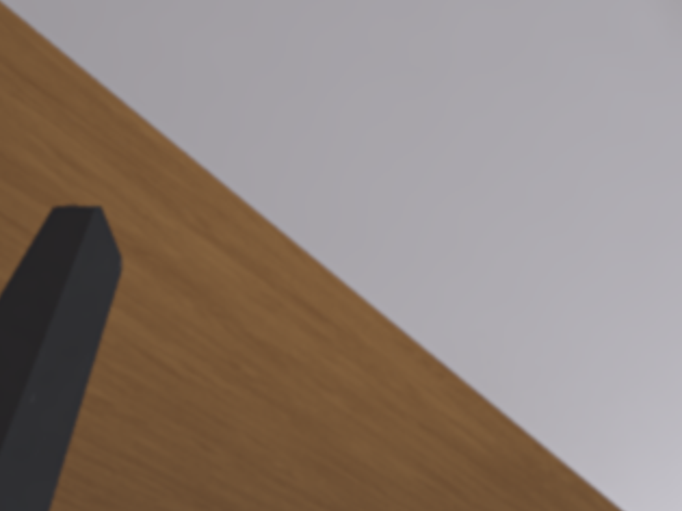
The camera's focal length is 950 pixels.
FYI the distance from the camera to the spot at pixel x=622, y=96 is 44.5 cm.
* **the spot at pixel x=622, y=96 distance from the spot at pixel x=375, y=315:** 208.9 cm
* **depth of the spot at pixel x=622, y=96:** 44.5 cm
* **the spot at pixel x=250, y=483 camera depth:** 339.3 cm
